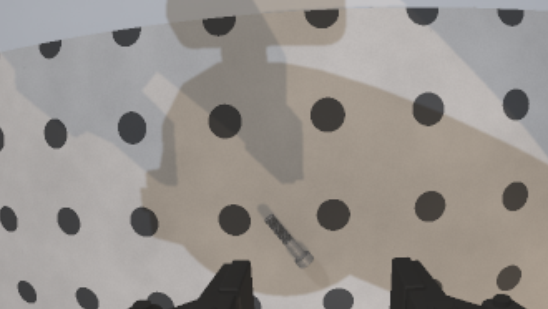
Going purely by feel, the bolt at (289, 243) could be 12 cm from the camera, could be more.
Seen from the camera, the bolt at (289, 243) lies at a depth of 17 cm.
